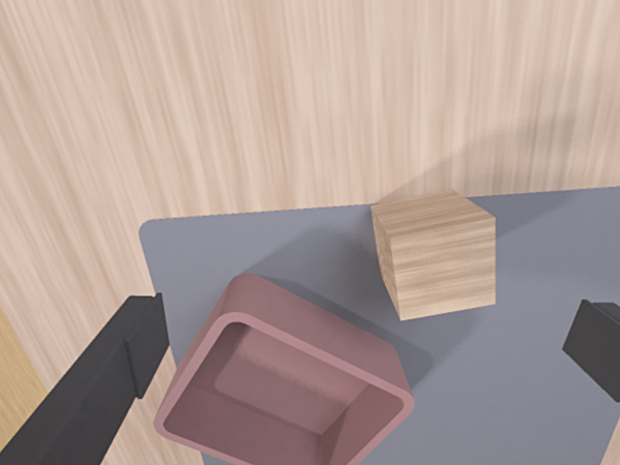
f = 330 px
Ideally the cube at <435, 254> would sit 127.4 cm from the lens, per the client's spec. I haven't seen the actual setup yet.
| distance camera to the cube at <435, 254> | 16.6 cm |
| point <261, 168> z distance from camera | 19.8 cm |
